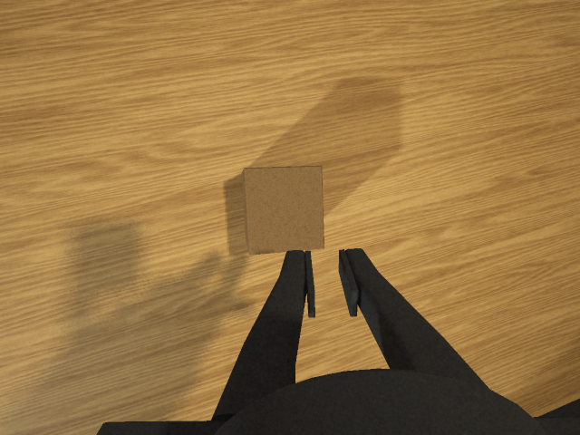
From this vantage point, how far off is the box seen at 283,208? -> 206 millimeters.
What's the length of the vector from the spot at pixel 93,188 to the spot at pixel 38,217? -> 49 millimeters.
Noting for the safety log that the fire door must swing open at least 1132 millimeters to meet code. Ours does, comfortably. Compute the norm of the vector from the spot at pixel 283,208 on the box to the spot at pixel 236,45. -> 160 millimeters.
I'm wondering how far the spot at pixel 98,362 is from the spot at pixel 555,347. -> 530 millimeters.
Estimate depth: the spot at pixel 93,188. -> 240 millimeters.
